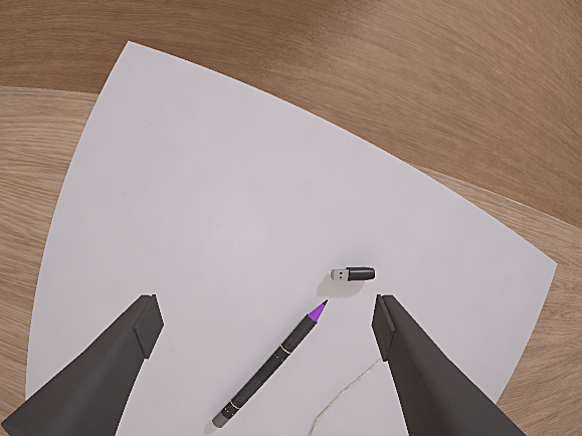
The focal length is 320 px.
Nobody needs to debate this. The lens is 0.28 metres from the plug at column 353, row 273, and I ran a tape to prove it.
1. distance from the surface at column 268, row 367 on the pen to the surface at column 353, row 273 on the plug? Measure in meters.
The Euclidean distance from the surface at column 268, row 367 on the pen to the surface at column 353, row 273 on the plug measures 0.116 metres.
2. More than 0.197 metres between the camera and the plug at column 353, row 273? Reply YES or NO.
YES
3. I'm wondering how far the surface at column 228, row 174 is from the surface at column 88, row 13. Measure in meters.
From the surface at column 88, row 13 to the surface at column 228, row 174 it is 1.358 metres.
